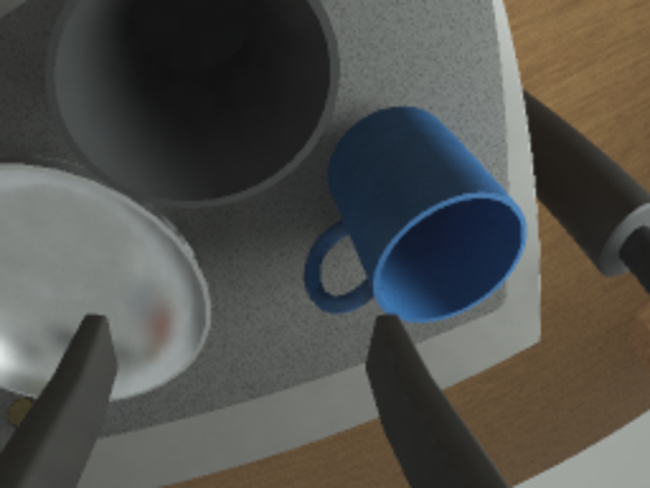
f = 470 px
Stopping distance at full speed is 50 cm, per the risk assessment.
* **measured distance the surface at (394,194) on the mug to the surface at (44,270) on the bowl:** 22.5 cm
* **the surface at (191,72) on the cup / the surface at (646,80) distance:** 138.2 cm
